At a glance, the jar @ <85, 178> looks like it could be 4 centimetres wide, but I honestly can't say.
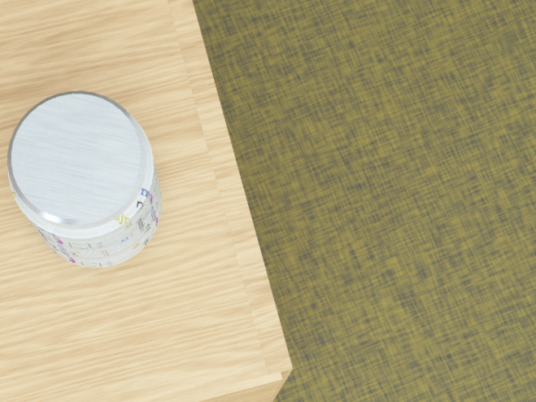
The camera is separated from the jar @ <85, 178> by 56 centimetres.
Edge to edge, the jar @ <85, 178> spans 6 centimetres.
